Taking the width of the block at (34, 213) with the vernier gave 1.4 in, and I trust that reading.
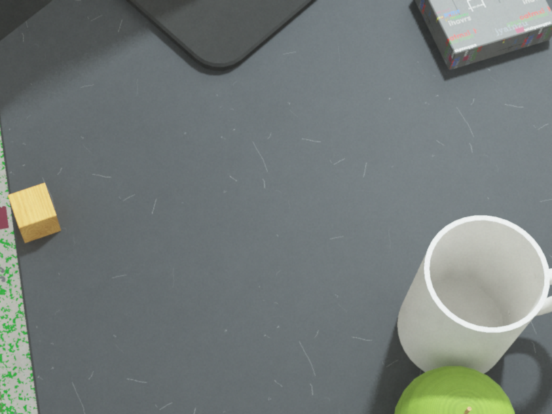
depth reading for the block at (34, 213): 40.4 in.
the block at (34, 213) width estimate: 1.4 in.
